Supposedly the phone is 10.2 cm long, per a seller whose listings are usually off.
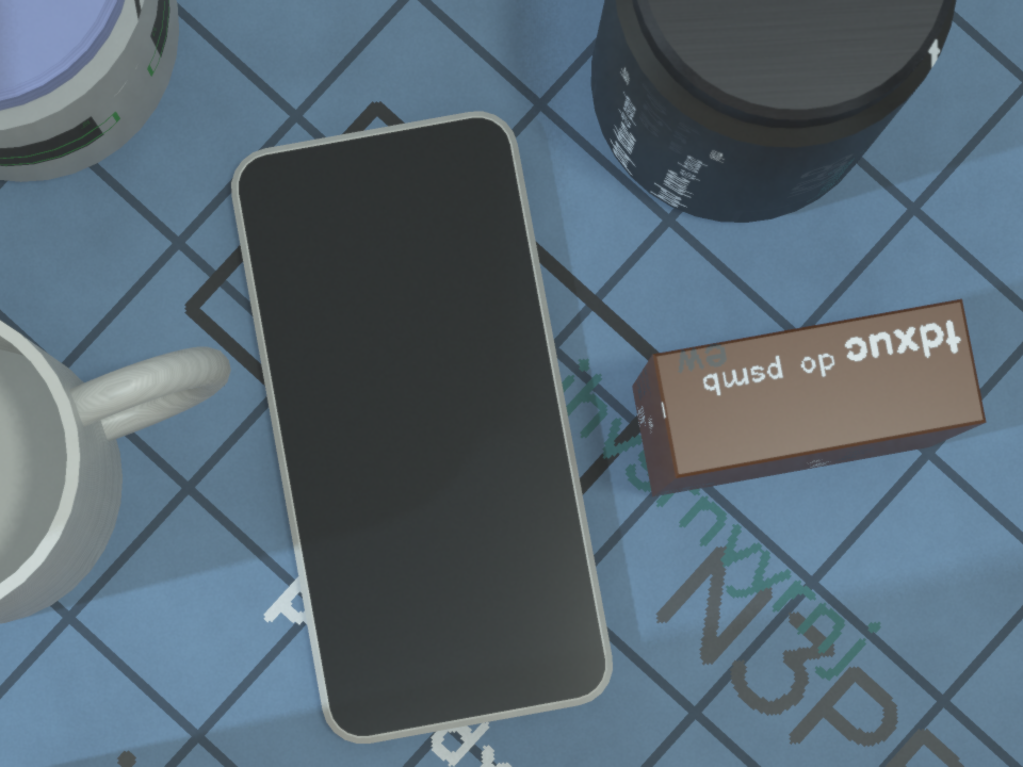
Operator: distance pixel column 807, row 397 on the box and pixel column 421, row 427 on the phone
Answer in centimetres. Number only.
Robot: 12.3
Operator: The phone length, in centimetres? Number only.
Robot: 15.8
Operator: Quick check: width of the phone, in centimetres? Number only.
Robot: 7.6
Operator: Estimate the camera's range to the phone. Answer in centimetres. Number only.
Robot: 80.7
